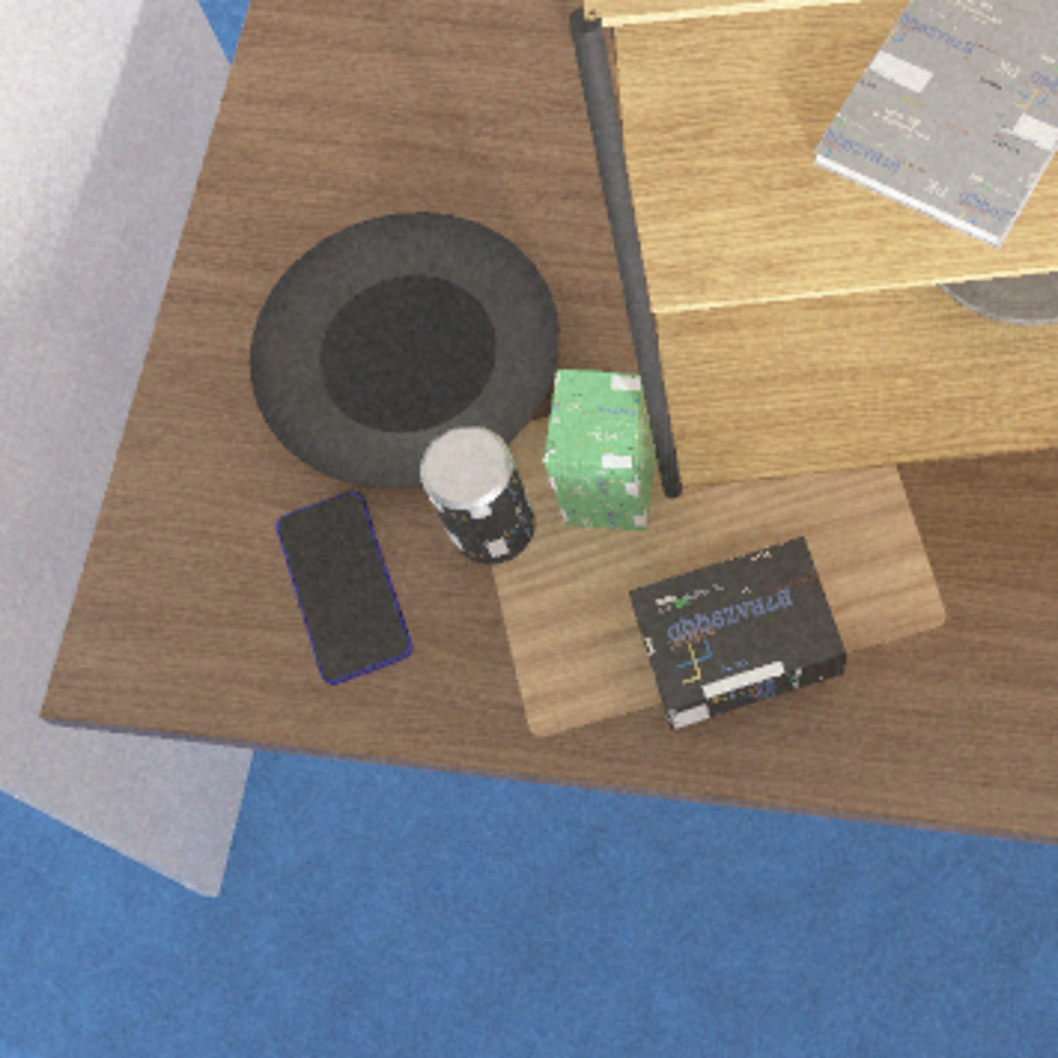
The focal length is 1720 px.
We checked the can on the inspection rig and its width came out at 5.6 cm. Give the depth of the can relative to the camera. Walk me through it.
True span ≈ 5.6 cm (as stated)
Edges: (438, 515), (516, 476)
Span in pixels = √((516 - 438)² + (515 - 476)²) = 87 px
Depth = focal length × true span / span in pixels = 1720 × 5.6 / 87 = 110.7 cm
